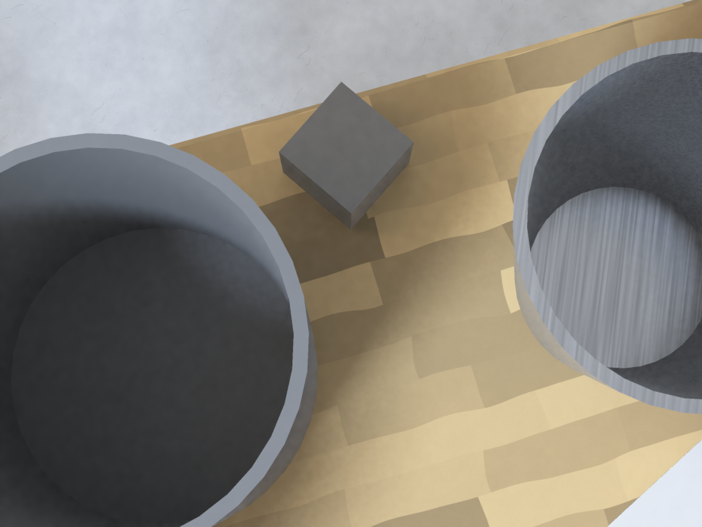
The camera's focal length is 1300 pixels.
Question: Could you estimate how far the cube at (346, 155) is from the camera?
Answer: approximately 33.6 cm

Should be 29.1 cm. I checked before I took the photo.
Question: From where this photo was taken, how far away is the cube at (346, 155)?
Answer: 29.1 cm

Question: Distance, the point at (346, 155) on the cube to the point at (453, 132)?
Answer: approximately 3.5 cm

